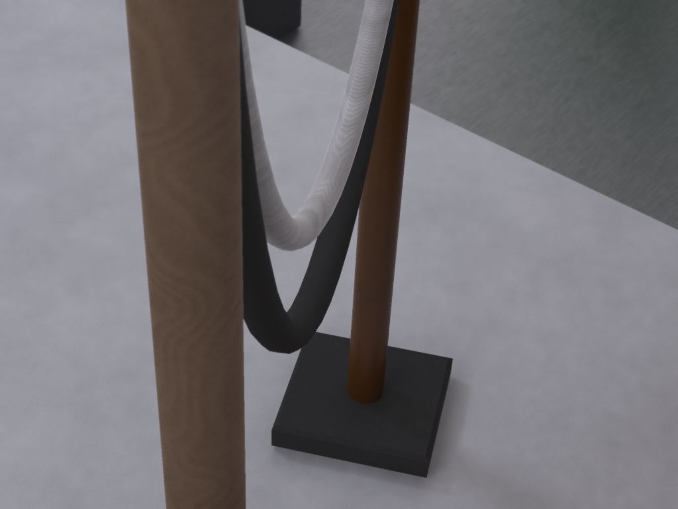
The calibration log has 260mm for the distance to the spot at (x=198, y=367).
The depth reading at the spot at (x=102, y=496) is 574mm.
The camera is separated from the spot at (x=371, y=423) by 594mm.
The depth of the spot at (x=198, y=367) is 260mm.
